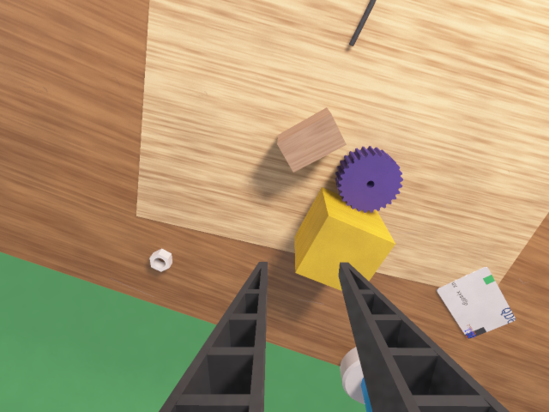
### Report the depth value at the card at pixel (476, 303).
The scene depth at the card at pixel (476, 303) is 339 mm.

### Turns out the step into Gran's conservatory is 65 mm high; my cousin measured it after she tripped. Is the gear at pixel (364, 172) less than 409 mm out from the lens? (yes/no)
yes

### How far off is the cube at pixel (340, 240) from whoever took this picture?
The scene depth at the cube at pixel (340, 240) is 248 mm.

